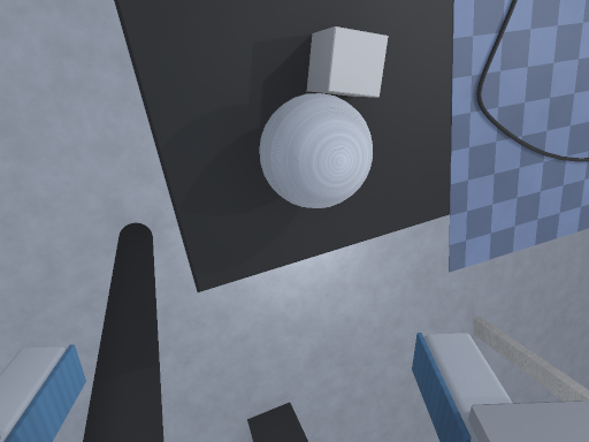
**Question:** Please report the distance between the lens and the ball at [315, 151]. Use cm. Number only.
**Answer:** 20

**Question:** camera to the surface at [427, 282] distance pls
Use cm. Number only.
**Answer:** 156

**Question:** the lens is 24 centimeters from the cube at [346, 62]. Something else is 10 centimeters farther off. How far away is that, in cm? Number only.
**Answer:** 34

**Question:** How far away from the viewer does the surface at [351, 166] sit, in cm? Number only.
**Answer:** 22

